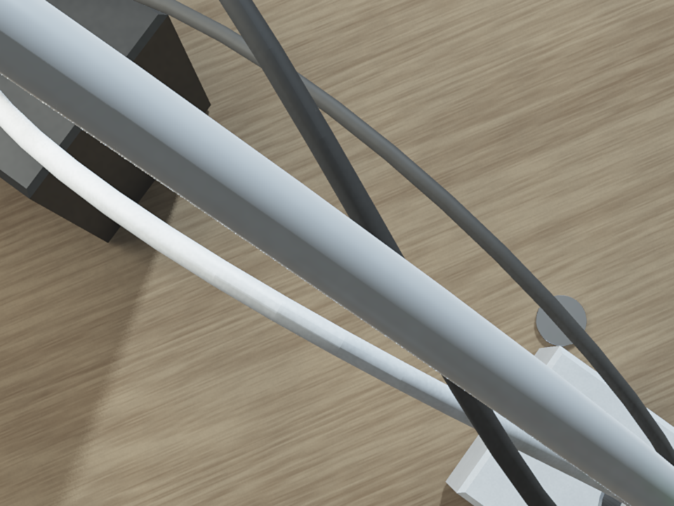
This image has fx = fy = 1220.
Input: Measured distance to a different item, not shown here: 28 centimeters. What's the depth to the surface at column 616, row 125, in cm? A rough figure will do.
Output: 49
